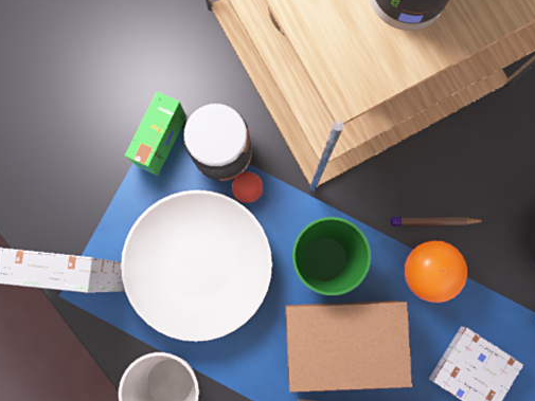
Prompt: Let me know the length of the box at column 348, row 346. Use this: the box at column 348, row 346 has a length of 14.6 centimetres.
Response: 14.6 centimetres

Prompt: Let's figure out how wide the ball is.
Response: About 3.8 centimetres

